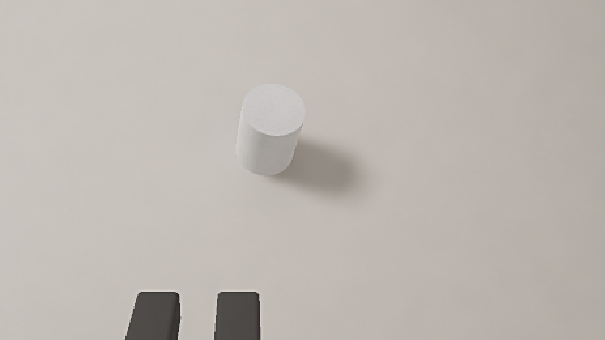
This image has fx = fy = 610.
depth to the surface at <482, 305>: 24.7 centimetres
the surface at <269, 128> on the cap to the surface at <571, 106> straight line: 16.6 centimetres
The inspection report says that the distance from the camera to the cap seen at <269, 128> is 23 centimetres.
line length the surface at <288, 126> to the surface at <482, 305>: 10.3 centimetres
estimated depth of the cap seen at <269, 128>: 23 centimetres
